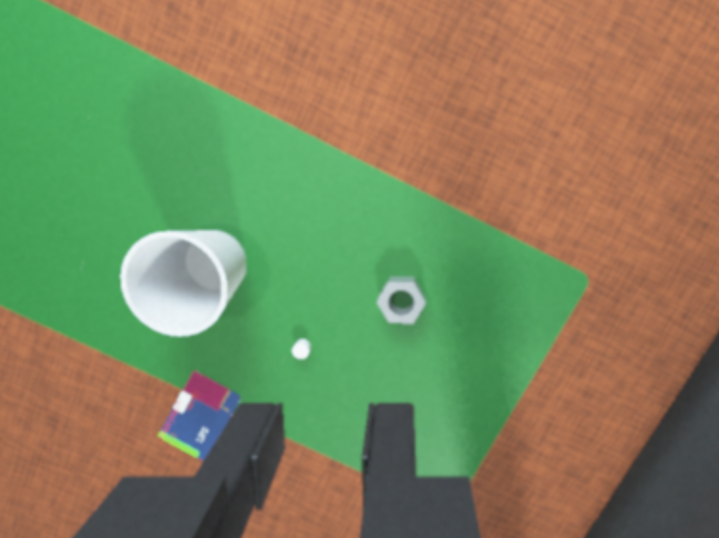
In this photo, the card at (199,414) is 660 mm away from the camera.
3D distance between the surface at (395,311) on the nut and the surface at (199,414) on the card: 268 mm
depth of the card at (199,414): 660 mm
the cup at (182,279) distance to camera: 603 mm
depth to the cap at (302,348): 611 mm
